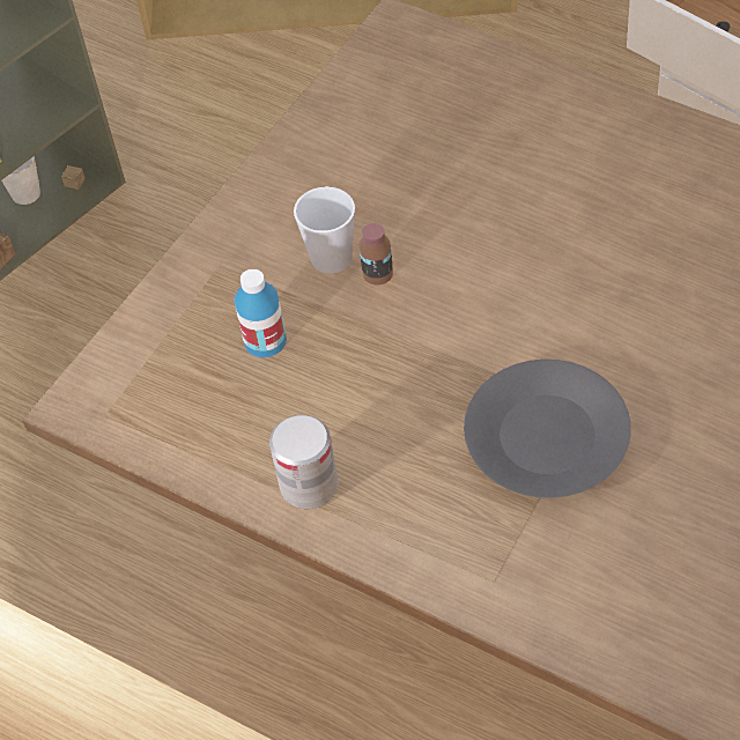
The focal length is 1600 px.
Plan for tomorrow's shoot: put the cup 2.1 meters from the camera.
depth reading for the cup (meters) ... 2.2
